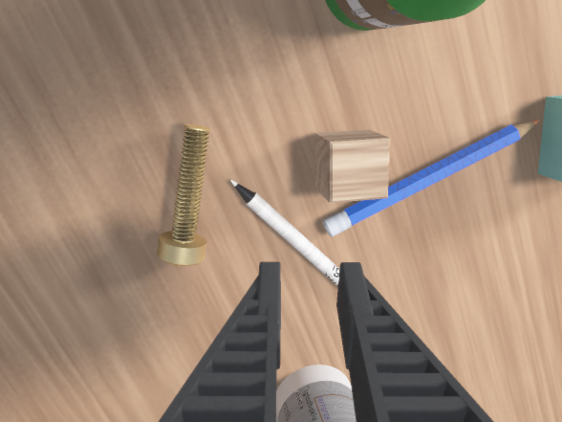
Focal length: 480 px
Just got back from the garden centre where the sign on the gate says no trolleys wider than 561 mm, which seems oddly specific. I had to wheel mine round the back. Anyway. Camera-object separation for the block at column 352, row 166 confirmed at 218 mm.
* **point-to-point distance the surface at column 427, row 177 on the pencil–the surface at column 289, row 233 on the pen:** 77 mm
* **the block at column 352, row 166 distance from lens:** 218 mm
